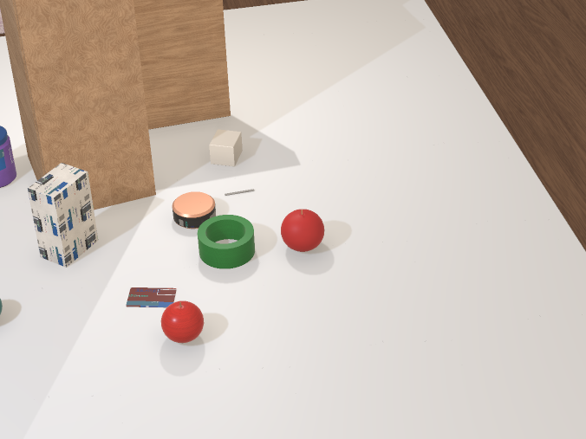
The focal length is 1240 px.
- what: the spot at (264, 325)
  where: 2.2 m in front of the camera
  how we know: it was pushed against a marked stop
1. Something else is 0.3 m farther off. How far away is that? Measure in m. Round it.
2.5 m.
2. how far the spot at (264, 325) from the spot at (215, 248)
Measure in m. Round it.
Approx. 0.2 m.
